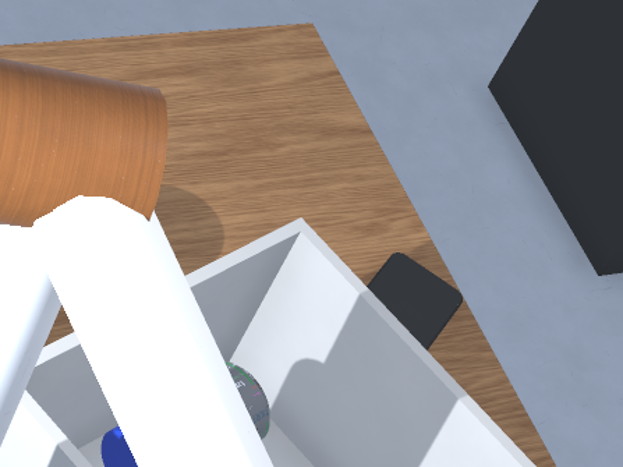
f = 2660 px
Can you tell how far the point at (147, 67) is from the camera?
Looks like 2.24 m.
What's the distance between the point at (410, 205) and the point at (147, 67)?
About 0.25 m apart.
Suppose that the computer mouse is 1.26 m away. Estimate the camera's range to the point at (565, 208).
Depth: 3.61 m.
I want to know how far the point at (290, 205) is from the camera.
About 2.19 m.
